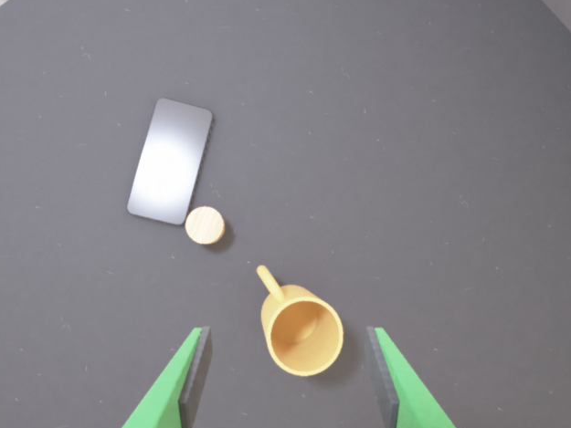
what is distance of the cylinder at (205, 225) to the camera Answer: 40.1cm.
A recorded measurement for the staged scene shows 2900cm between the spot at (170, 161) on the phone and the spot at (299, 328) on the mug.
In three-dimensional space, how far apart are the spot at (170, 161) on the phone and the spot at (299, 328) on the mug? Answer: About 24.1cm, going by the photo. Is 2900cm a typo?
